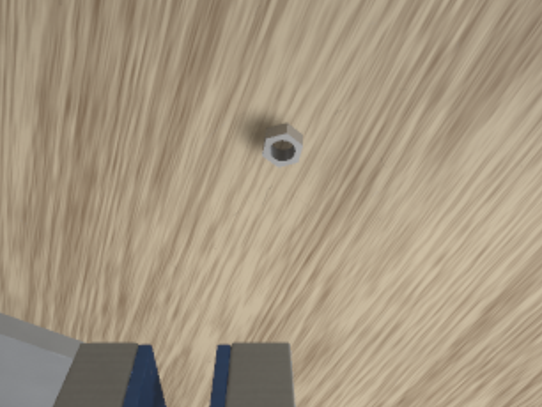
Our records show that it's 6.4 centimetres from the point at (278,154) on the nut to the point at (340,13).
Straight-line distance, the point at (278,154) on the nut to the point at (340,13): 6.4 centimetres.
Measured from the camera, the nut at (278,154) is 23.8 centimetres away.
